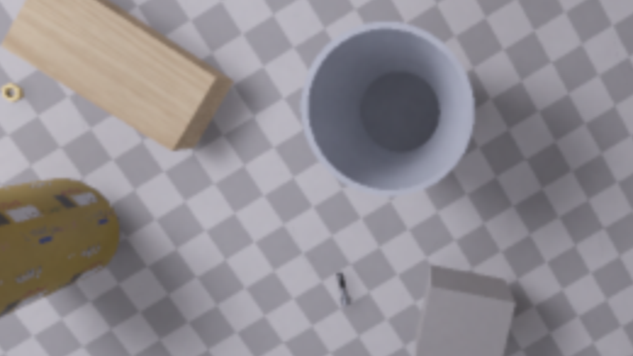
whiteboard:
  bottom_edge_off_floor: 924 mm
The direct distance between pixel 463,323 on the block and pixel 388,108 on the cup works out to 143 mm.
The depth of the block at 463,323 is 336 mm.
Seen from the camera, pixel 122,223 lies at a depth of 427 mm.
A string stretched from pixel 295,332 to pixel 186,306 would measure 74 mm.
